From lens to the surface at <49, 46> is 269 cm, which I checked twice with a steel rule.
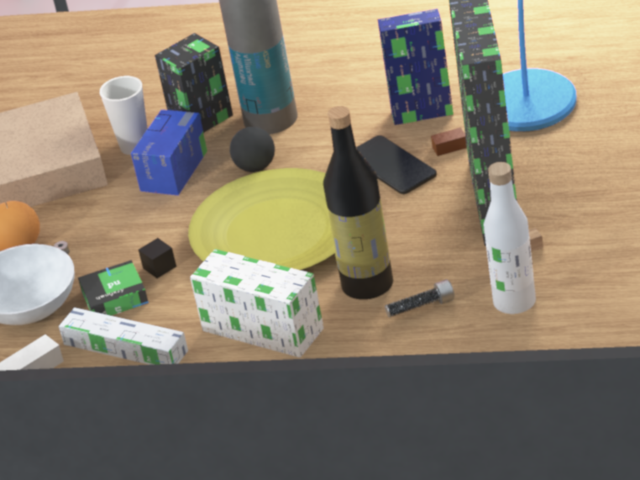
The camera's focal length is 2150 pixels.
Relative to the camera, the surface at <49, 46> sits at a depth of 269 cm.
